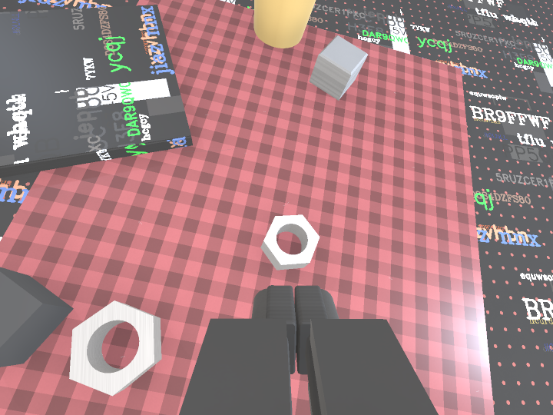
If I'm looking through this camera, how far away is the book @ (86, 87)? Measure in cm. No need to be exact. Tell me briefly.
The book @ (86, 87) sits about 22 centimeters away.
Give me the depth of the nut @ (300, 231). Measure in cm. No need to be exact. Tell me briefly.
Close to 20 centimeters.
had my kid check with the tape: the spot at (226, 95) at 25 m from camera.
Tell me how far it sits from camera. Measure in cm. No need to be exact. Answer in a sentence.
Roughly 25 centimeters. The 25 m figure must have the wrong number or unit.
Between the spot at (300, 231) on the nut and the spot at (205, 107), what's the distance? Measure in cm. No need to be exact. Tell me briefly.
Roughly 13 centimeters in a straight line.
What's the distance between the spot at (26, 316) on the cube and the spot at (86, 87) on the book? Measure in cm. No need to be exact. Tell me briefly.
The distance is about 16 centimeters.
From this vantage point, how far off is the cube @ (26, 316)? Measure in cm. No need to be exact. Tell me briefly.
14 centimeters.
